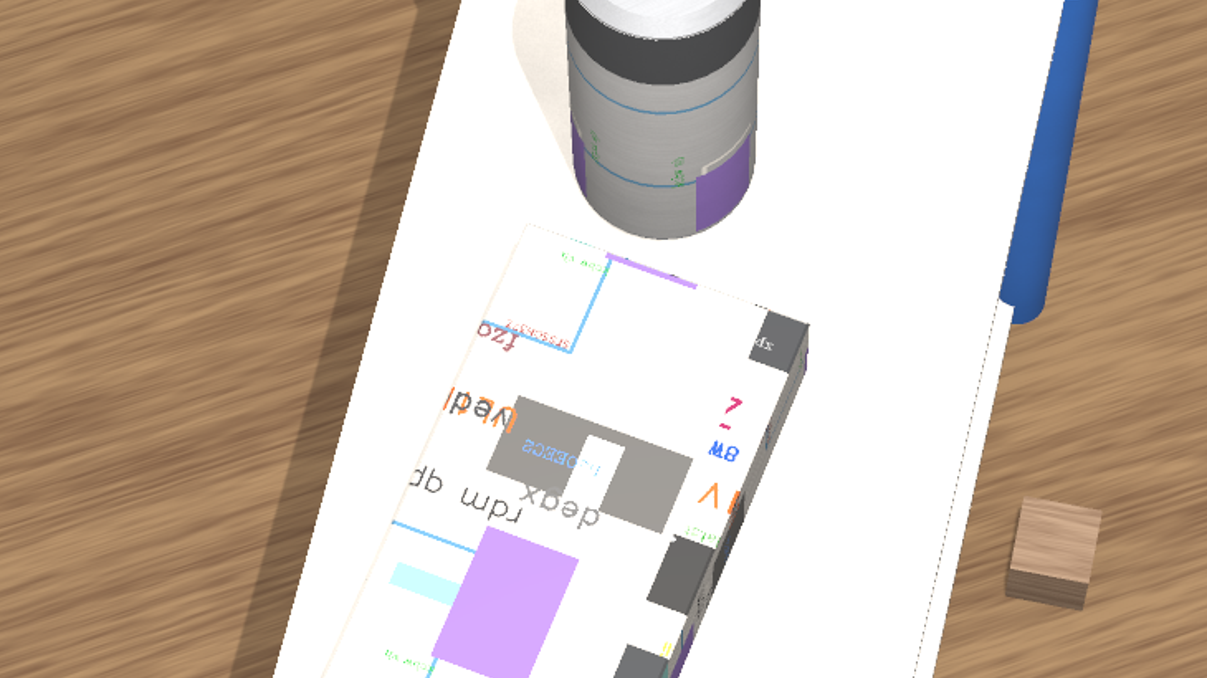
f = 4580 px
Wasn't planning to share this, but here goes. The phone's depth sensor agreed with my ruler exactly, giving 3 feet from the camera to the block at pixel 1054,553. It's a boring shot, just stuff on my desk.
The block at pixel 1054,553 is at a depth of 3 feet.
